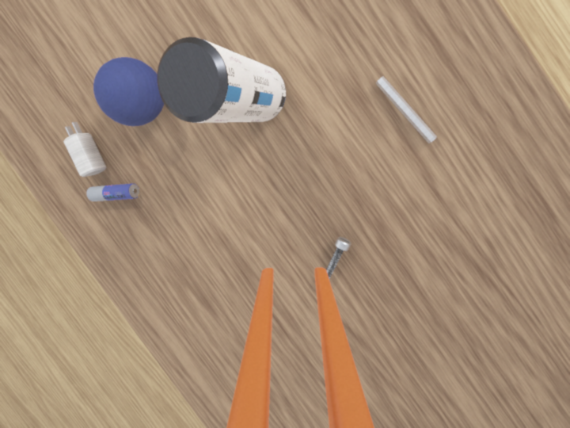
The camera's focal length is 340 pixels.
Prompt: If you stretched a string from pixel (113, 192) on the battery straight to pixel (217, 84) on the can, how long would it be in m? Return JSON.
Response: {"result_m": 0.259}

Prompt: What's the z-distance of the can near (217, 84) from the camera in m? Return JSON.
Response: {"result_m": 0.218}

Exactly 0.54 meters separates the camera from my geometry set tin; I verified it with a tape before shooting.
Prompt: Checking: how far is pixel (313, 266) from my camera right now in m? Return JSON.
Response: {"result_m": 0.378}

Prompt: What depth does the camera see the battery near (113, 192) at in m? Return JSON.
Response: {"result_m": 0.412}

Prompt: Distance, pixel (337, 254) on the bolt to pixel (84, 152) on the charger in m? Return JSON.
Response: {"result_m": 0.314}

